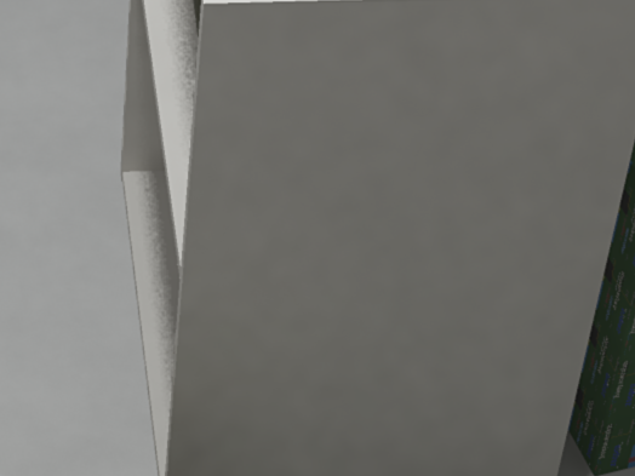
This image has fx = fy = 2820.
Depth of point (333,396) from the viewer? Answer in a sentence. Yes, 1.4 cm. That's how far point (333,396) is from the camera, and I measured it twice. 1.4 cm can't be right. It looks like about 1.42 m.
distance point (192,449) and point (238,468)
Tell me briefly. approx 0.03 m
